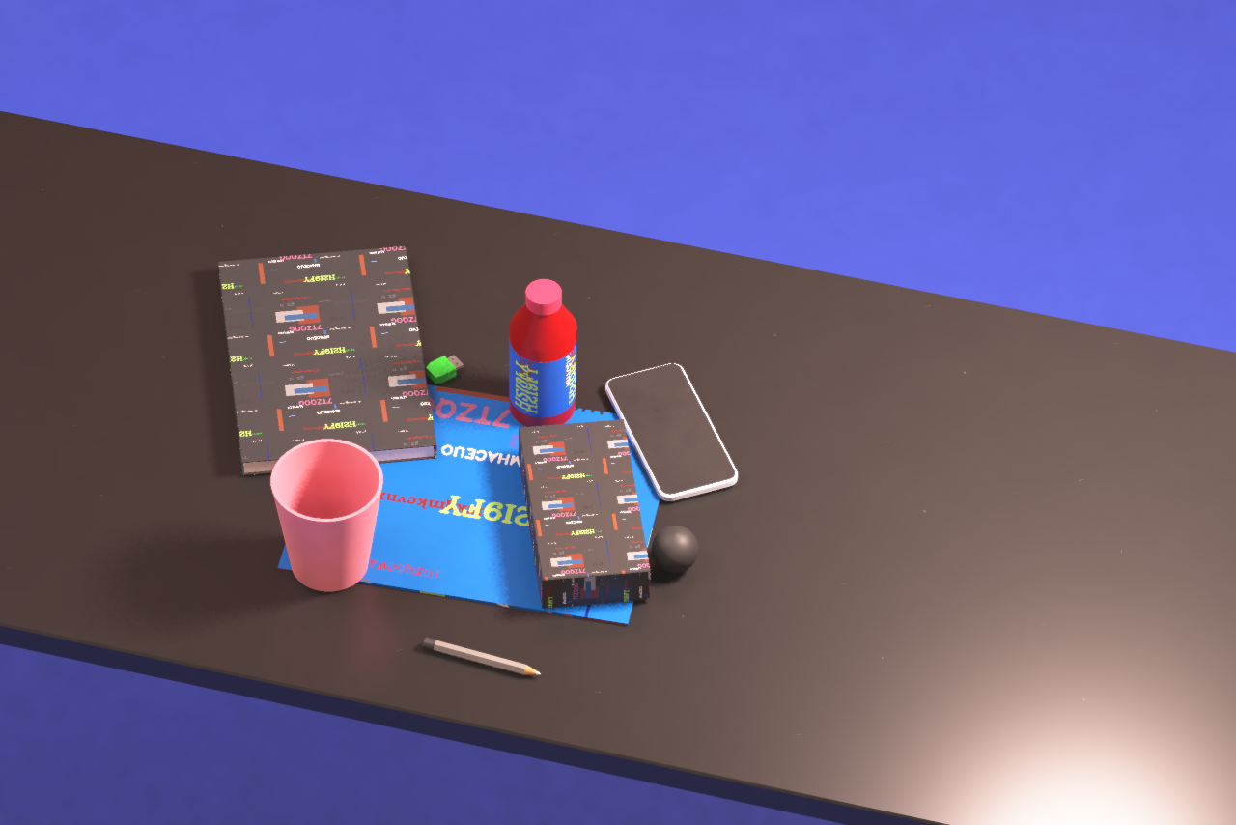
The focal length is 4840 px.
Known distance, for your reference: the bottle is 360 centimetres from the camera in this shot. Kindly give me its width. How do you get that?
Depth = 360.0 cm (your figure)
Endpoints: (510, 353), (575, 353)
Span in the image = 575 - 510 = 65 px
True span = depth * span in the image / focal length = 360.0 * 65 / 4840 = 4.8 cm
